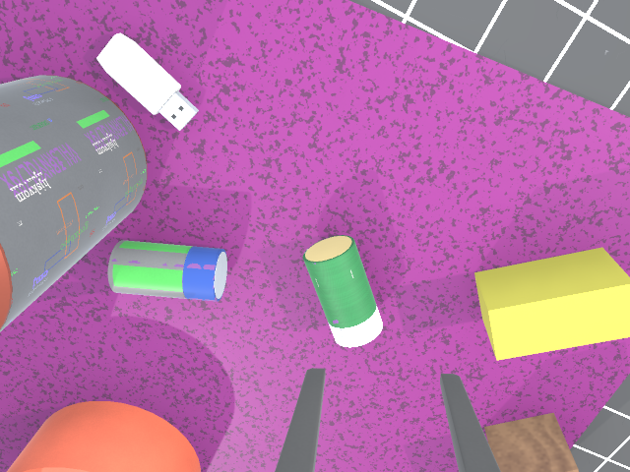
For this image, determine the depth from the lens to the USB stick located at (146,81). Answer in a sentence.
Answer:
The depth of the USB stick located at (146,81) is 227 mm.
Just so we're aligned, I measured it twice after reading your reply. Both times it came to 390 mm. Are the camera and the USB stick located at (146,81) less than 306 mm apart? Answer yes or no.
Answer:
No
